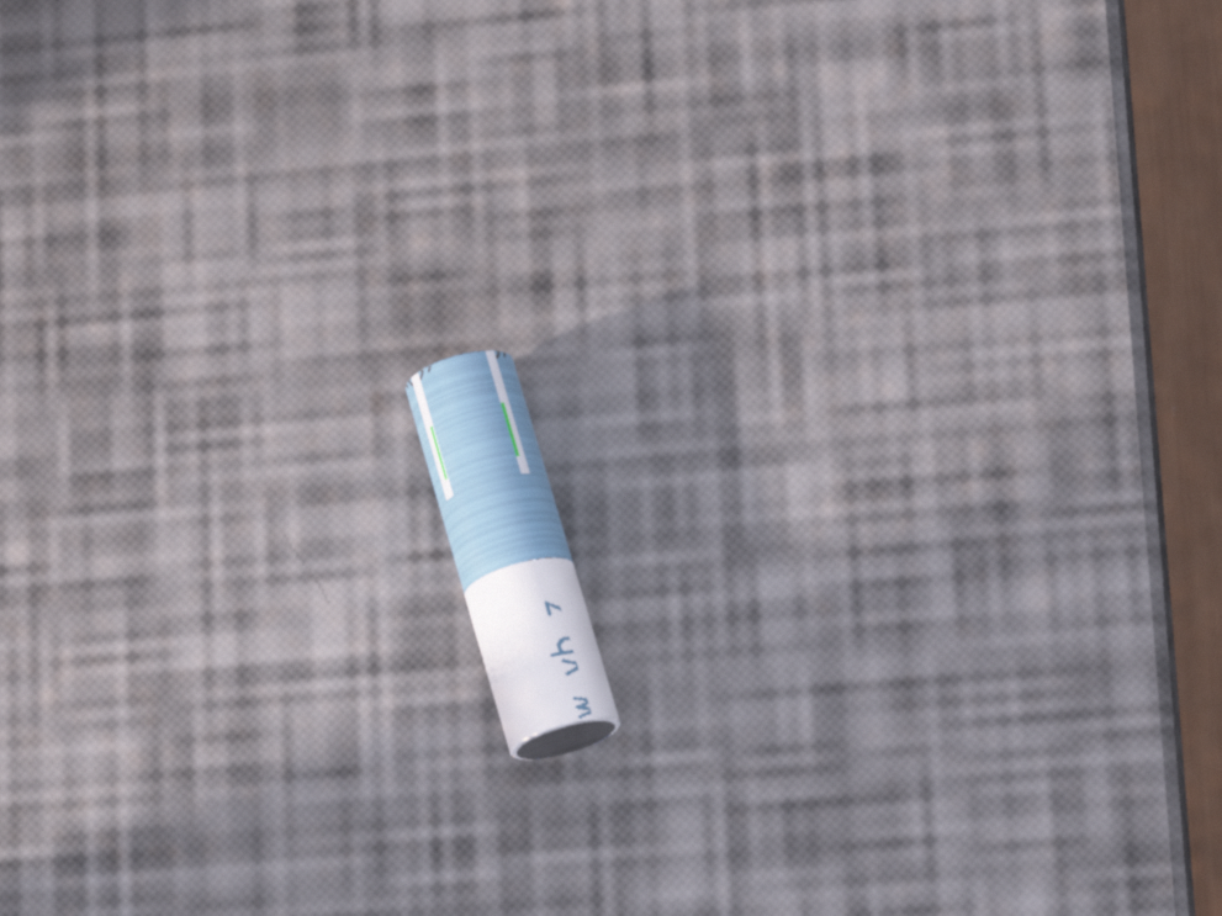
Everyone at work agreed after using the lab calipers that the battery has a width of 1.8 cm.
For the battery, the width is 1.8 cm.
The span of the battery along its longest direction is 6.7 cm.
